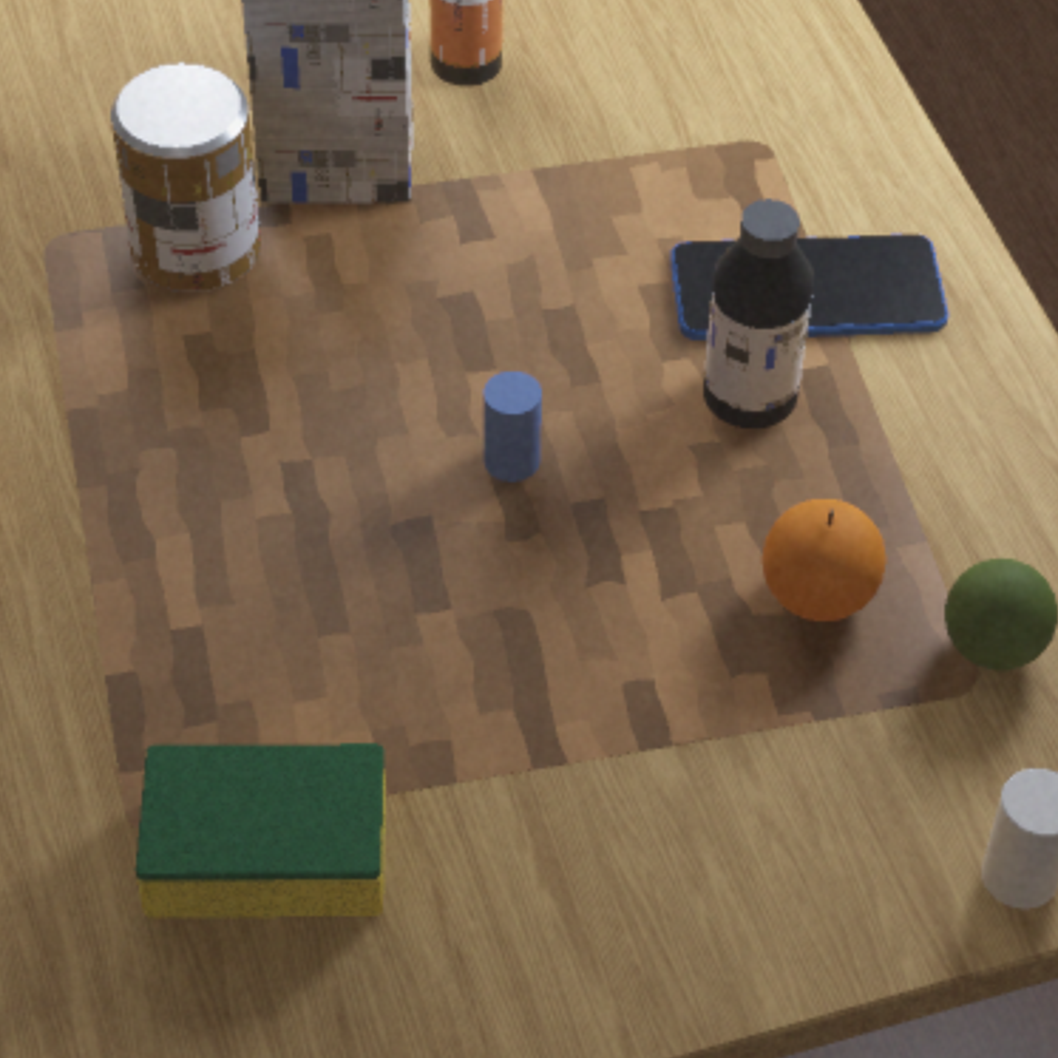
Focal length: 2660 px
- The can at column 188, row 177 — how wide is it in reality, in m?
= 0.07
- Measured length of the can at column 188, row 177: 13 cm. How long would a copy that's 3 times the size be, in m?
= 0.39
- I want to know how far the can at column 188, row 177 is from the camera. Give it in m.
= 1.48
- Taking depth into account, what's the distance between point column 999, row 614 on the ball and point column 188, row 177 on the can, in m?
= 0.51
